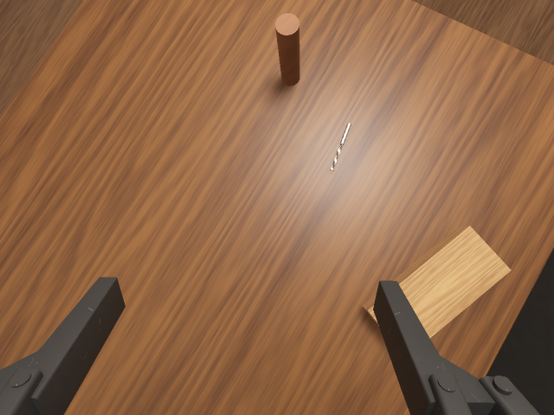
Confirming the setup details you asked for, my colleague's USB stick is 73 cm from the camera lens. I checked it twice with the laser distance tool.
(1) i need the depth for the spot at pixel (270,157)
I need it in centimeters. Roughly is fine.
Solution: 34
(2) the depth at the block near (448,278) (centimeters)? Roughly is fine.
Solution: 29
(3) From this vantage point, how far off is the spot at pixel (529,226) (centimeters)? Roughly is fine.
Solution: 31
